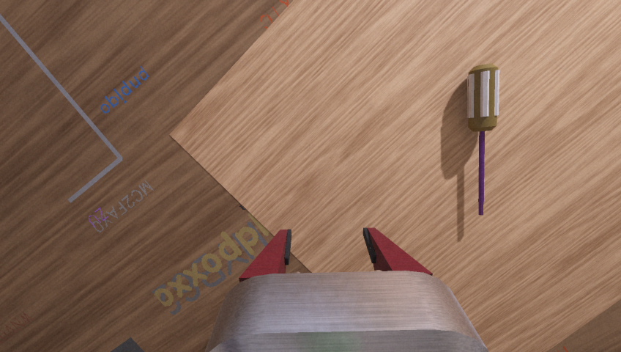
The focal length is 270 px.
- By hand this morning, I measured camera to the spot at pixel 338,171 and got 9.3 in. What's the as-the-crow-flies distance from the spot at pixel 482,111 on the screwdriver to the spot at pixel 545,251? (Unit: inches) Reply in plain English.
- Straight line: 5.9 in.
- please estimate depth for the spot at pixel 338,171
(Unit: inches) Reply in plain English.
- 9.3 in.
